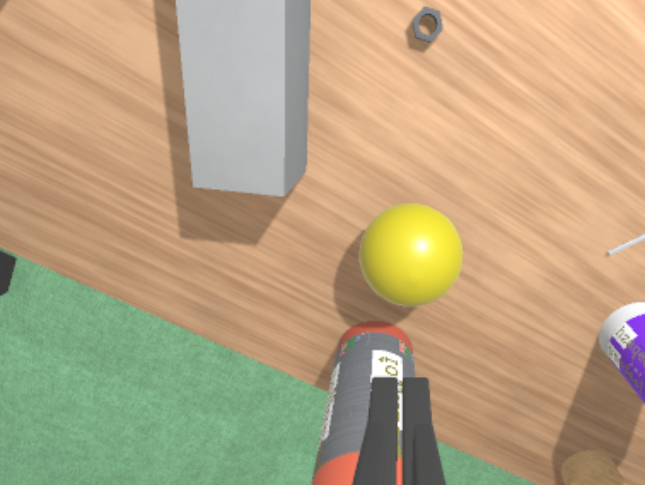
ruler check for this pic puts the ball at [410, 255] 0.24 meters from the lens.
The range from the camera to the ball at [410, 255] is 0.24 meters.
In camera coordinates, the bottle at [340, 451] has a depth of 0.237 meters.
